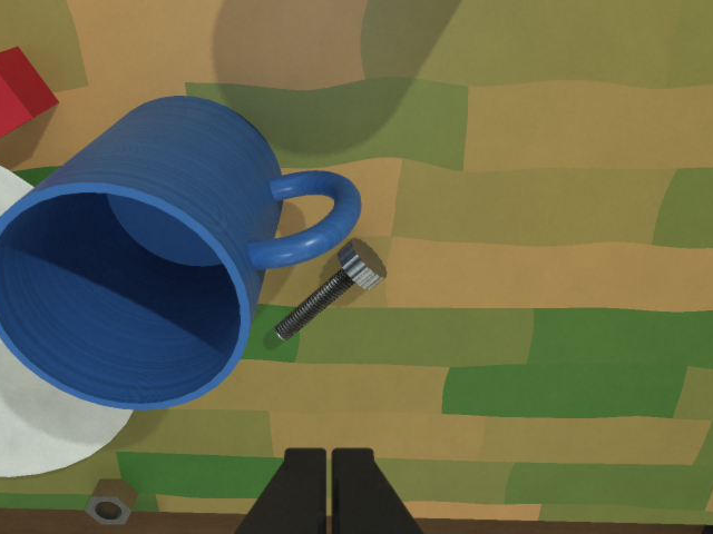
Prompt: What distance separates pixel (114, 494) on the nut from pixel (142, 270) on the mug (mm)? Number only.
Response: 169

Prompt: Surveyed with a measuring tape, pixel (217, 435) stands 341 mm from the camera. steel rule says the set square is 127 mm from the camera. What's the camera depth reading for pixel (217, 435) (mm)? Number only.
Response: 341

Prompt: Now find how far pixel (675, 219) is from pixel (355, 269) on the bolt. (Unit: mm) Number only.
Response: 147

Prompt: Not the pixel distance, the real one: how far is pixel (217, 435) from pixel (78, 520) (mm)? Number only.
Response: 1463

